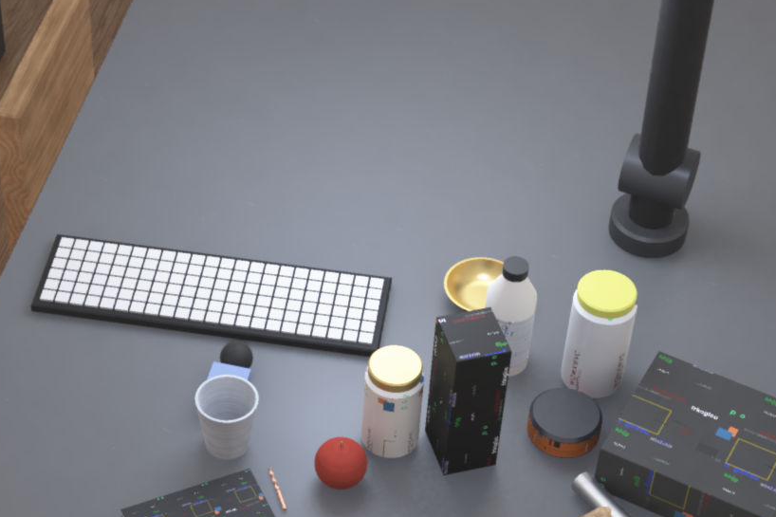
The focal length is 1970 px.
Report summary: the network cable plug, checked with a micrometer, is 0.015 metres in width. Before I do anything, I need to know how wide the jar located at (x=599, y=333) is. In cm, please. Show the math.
Distance from the camera ≈ 228.7 cm
Opposite edges: (568, 327), (630, 340)
Apparent size = √((630 - 568)² + (340 - 327)²) = 63 px
Real size = distance from the camera · apparent size / focal length = 228.7 · 63 / 1970 = 7.3 cm
